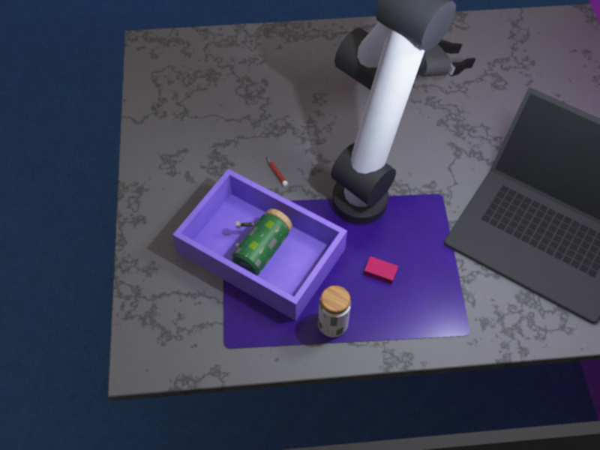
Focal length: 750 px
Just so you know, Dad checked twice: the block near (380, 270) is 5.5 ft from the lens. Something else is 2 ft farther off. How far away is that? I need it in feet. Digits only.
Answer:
7.5
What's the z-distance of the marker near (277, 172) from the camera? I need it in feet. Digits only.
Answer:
6
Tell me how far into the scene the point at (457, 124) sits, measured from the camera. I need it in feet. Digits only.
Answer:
6.4
